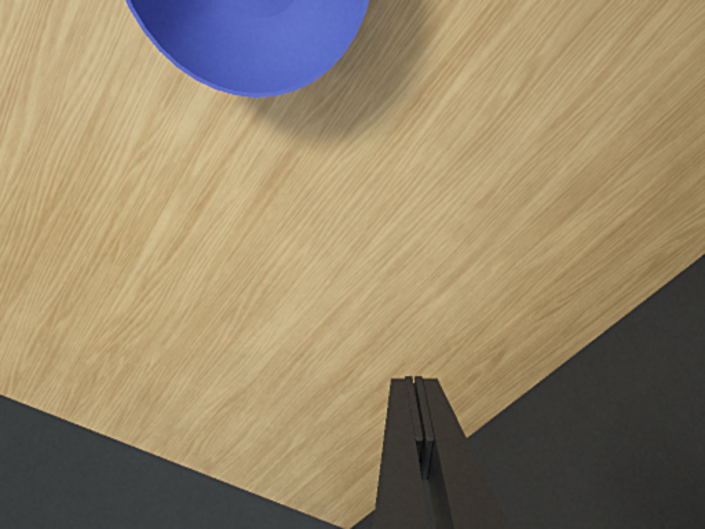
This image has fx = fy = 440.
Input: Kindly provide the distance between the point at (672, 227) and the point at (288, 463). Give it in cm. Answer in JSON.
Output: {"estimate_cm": 56.6}
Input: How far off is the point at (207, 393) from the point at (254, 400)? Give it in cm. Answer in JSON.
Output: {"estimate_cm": 5.9}
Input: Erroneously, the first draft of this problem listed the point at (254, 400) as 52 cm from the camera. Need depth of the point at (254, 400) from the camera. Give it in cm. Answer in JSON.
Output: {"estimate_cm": 56.7}
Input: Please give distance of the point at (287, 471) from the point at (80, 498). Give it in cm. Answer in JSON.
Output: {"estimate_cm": 191.8}
